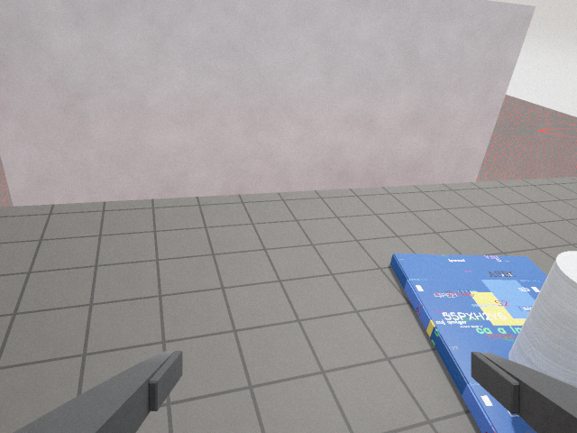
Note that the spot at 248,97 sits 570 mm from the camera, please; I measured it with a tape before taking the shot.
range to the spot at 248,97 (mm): 570
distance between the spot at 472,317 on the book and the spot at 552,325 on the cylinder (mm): 63
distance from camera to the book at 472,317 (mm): 259
